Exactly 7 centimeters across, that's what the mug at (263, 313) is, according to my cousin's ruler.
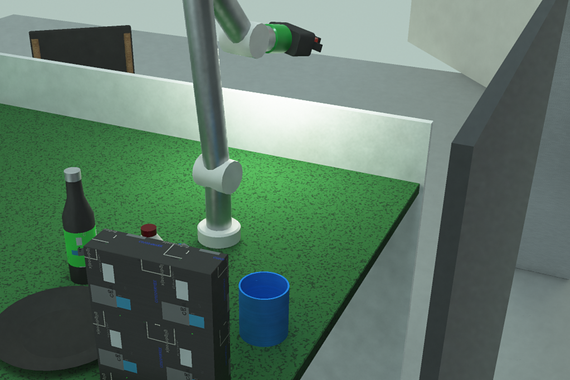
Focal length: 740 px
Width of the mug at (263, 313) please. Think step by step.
Physical size ≈ 7.0 cm (as stated)
There's nothing to calculate: the width is 7.0 cm.
